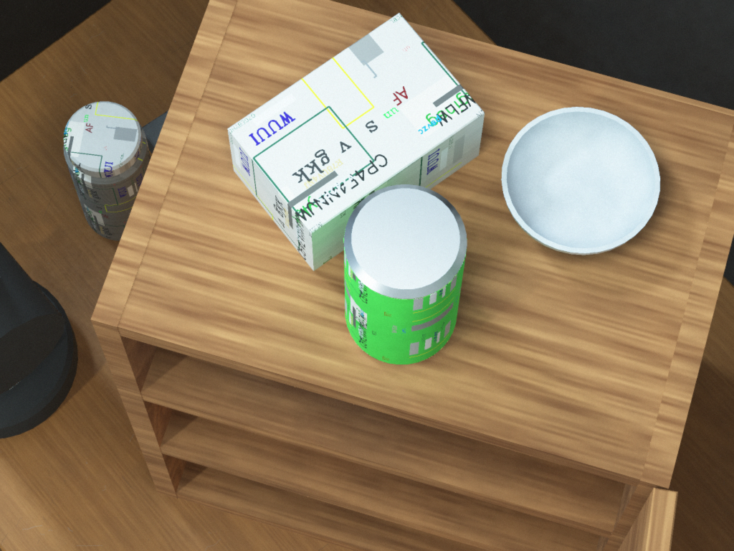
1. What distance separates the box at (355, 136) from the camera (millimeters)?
1132 mm
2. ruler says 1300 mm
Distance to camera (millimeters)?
1300 mm
